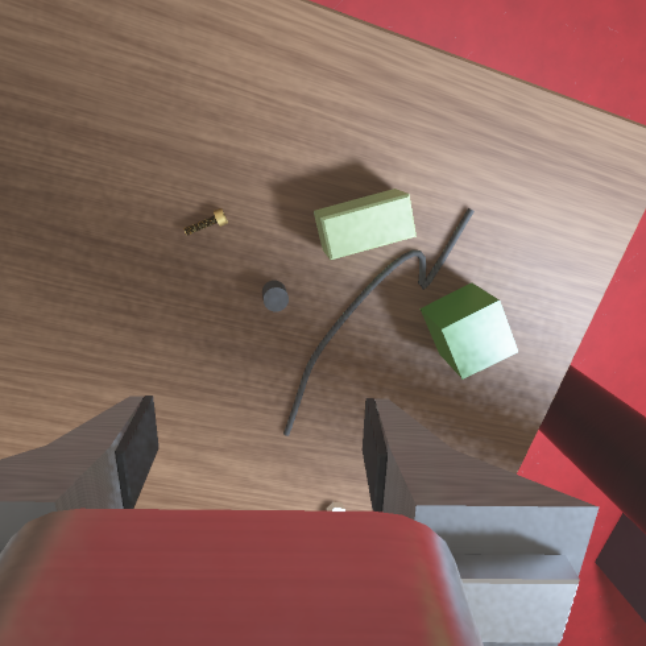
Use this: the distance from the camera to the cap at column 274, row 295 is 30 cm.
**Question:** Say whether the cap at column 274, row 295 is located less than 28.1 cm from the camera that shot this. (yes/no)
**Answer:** No.

